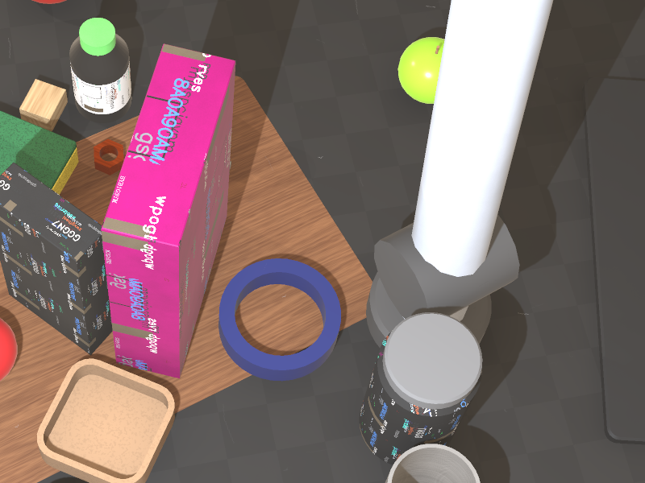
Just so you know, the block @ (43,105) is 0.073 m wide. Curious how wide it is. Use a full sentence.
The block @ (43,105) has a width of 0.073 m.
